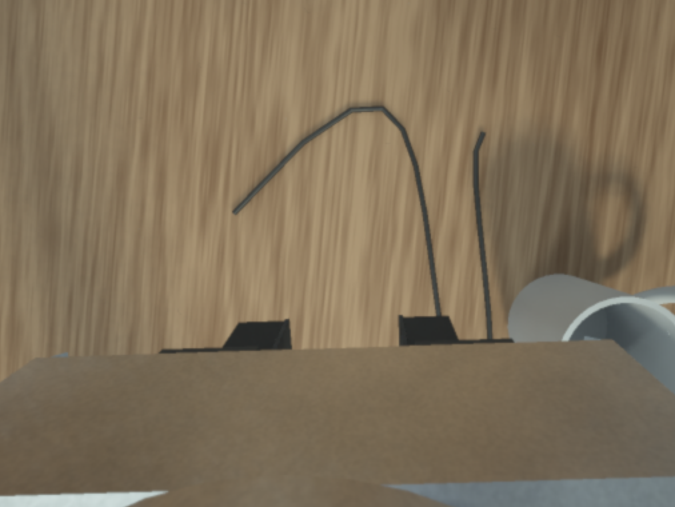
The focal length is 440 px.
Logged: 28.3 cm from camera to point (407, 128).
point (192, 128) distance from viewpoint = 29.5 cm
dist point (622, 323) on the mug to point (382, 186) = 17.4 cm
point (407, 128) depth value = 28.3 cm
